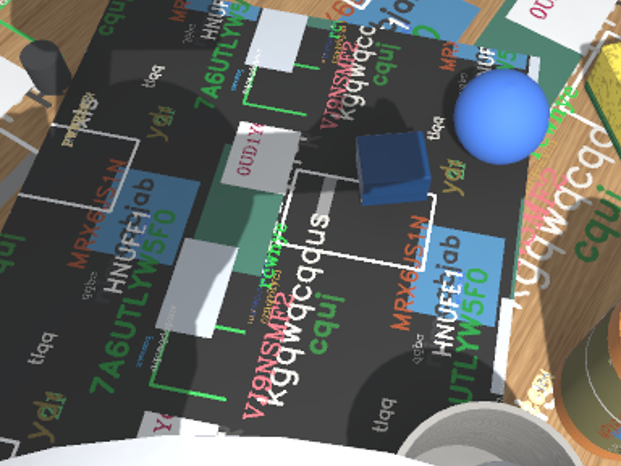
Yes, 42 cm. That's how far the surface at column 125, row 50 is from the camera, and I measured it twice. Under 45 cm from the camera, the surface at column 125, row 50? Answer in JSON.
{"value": true}
